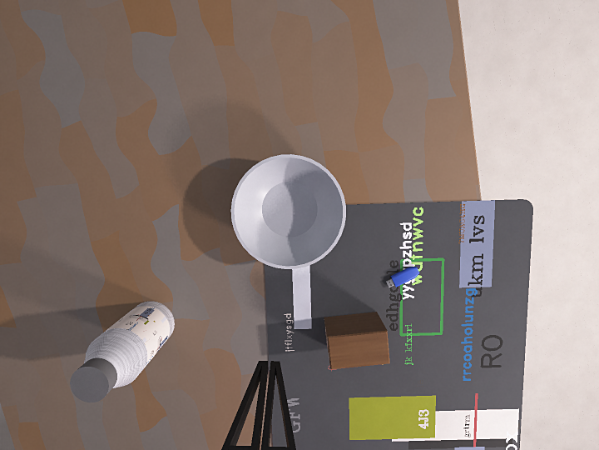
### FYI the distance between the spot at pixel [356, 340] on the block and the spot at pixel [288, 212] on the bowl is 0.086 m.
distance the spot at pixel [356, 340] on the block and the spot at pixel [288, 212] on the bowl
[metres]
0.086

